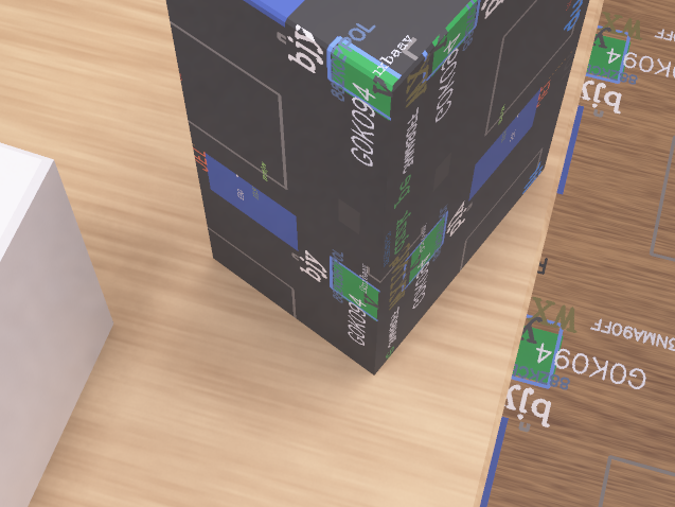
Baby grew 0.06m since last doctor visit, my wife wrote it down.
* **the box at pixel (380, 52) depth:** 0.286m
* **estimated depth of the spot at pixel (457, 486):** 0.412m
